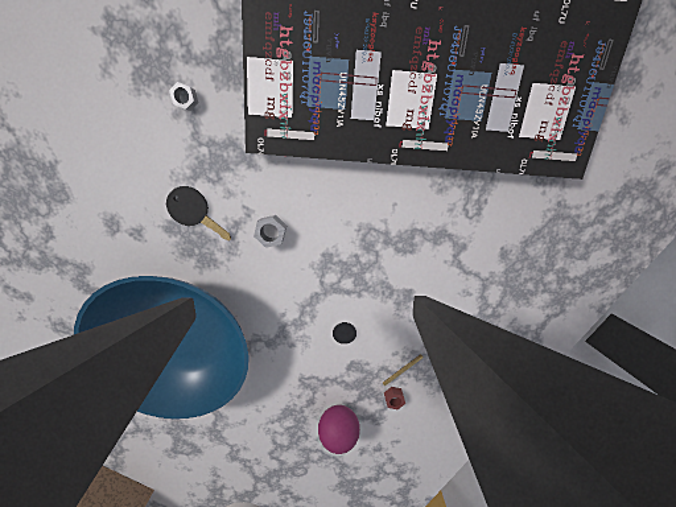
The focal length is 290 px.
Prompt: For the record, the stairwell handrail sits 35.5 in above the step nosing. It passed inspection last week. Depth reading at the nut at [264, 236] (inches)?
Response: 7.9 in

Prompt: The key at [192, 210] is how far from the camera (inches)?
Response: 7.7 in

